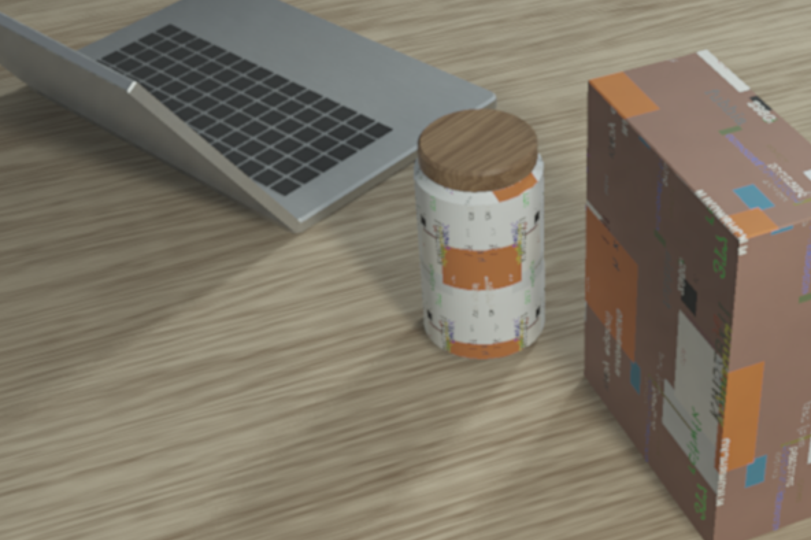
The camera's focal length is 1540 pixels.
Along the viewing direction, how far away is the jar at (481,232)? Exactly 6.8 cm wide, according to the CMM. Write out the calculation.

Actual size = 6.8 cm (from the question)
Endpoints: (419, 234), (543, 233)
Size in pixels = sqrt((543 - 419)**2 + (234 - 233)**2) = 124 px
Depth = focal length * actual size / size in pixels = 1540 * 6.8 / 124 = 84.5 cm
